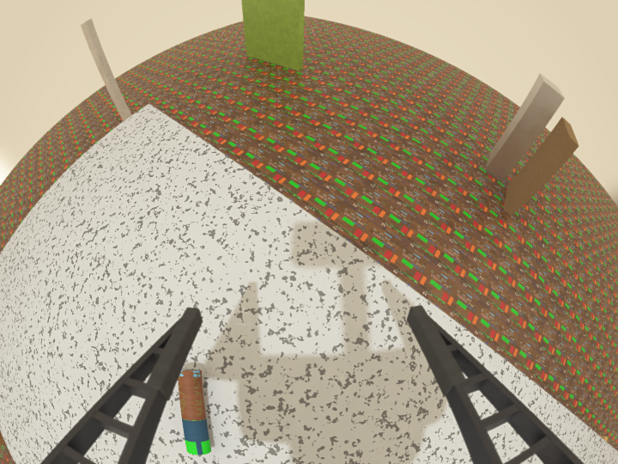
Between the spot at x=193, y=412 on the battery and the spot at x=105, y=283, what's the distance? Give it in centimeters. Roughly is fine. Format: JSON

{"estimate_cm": 15}

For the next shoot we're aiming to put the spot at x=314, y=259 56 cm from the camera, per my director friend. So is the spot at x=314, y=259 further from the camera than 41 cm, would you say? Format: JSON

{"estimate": false}

